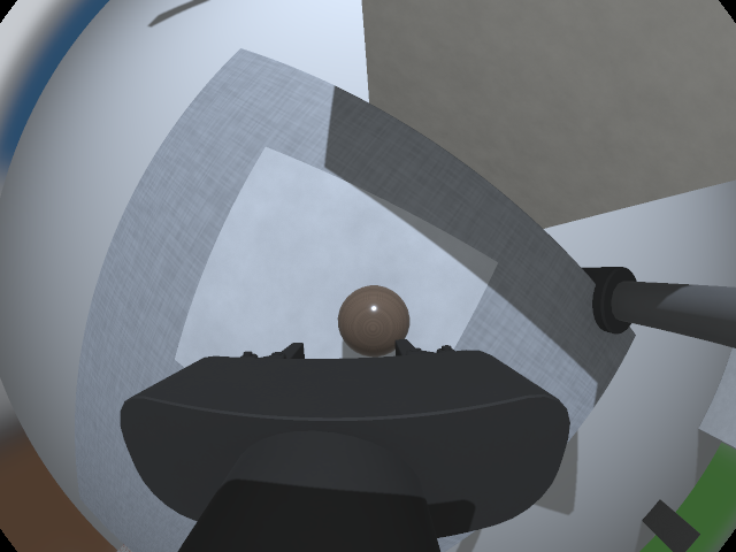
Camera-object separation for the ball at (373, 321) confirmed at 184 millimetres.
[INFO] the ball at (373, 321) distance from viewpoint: 184 millimetres
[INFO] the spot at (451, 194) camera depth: 234 millimetres
